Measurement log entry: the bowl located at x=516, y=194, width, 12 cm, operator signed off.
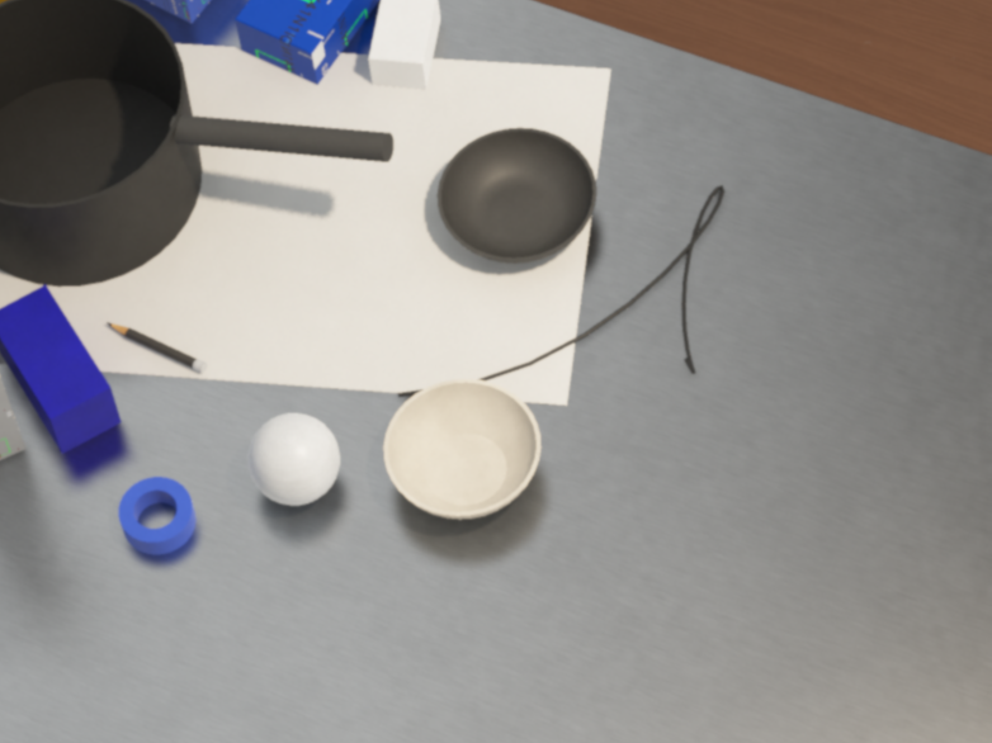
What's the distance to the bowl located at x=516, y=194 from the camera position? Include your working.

True size ≈ 12.0 cm (your figure)
Opposite edges: (438, 195), (595, 195)
Size in the image = 595 − 438 = 157 px
Focal length ≈ 3740 px
Depth = focal length × true size / size in the image = 3740 × 12.0 / 157 = 285.9 cm
